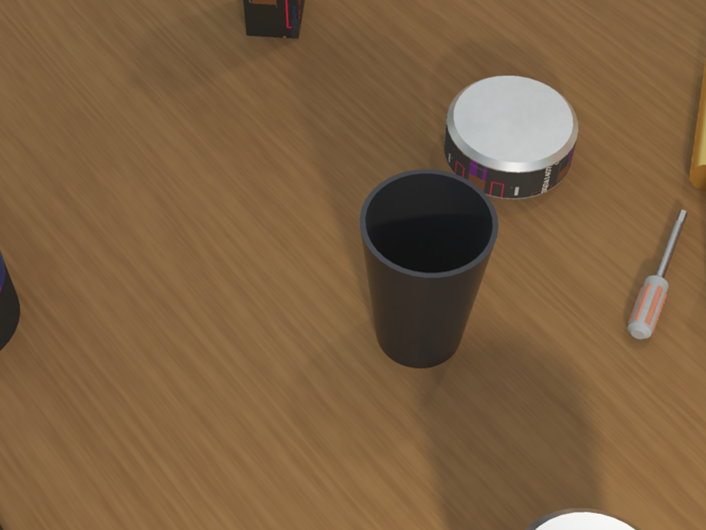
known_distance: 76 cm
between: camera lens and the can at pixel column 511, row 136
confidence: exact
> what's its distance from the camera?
76 cm, as you mentioned.
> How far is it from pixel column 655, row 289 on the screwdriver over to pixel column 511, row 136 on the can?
I get 13 cm.
